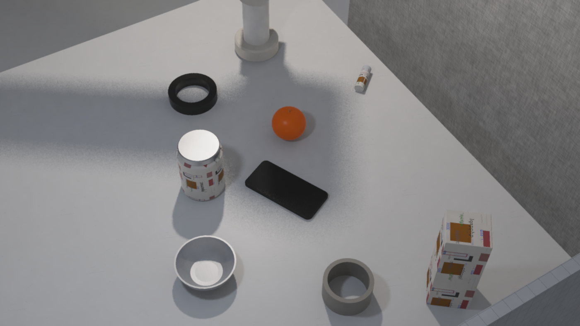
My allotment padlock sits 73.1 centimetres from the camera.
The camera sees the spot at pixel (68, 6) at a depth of 298.3 centimetres.
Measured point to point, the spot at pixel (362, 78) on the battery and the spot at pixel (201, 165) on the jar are 47.8 centimetres apart.
